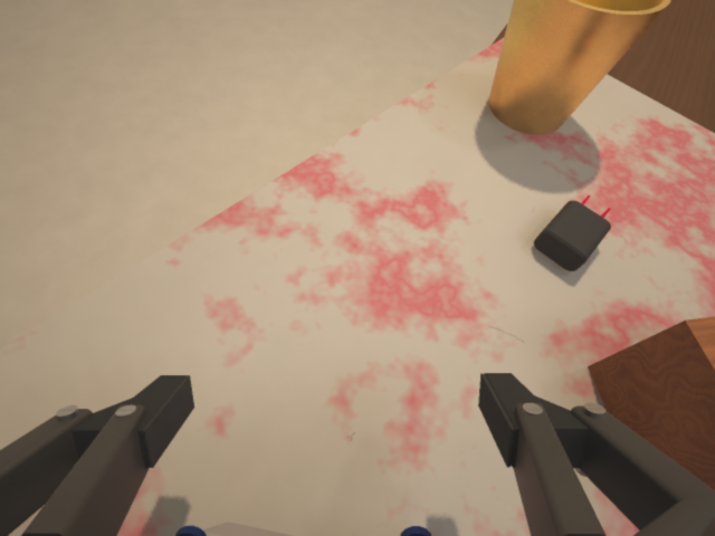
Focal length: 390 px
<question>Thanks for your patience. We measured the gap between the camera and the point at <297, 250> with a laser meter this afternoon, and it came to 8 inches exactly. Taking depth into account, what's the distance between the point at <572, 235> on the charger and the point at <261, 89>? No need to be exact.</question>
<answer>Going straight from the point at <572, 235> on the charger to the point at <261, 89> covers 47 inches.</answer>
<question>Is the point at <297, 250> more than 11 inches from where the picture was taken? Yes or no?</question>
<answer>No</answer>
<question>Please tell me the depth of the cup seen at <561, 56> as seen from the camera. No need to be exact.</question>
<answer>The depth of the cup seen at <561, 56> is 8 inches.</answer>
